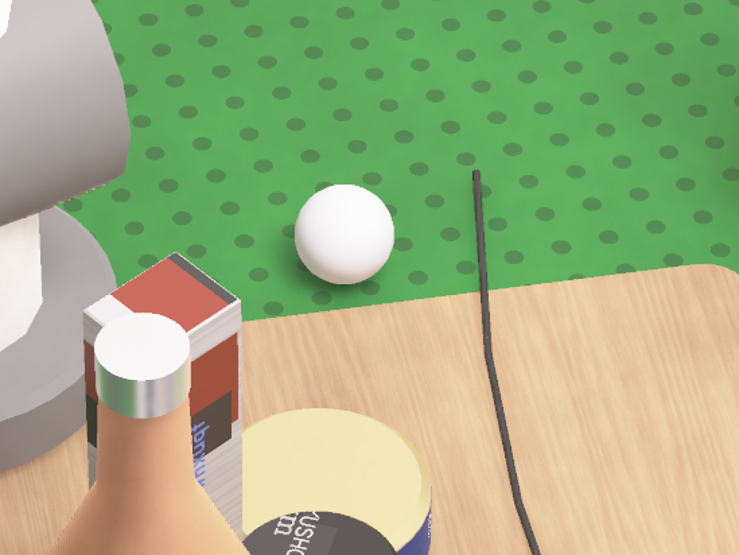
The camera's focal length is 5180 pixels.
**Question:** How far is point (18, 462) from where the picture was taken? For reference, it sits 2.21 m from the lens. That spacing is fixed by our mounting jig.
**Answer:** 2.21 m

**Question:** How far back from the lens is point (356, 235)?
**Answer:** About 2.27 m

